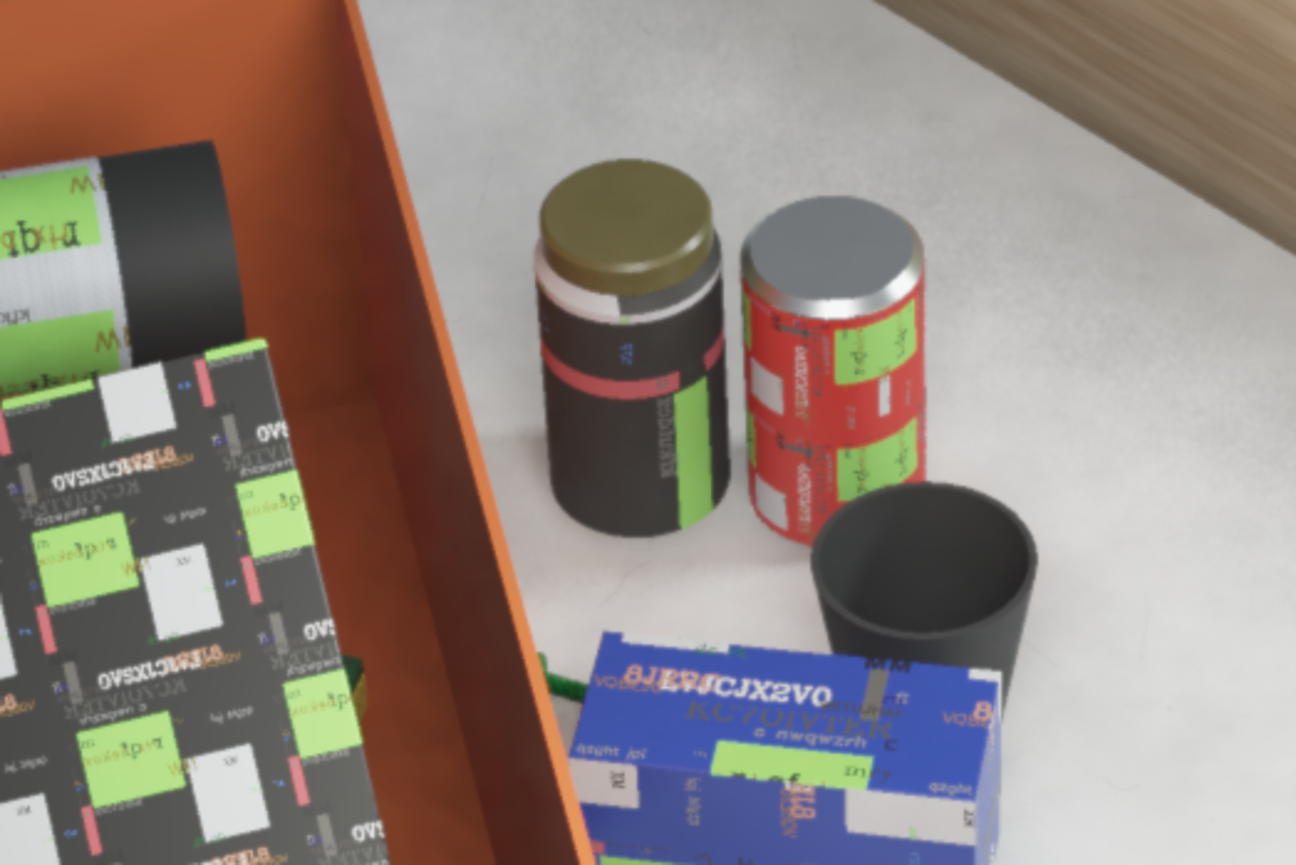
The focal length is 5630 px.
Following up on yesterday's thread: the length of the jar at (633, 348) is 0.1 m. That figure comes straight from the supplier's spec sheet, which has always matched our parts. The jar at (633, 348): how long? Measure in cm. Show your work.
Actual size: about 10.0 cm (given)
No estimate is needed, so the answer is 10.0 cm.
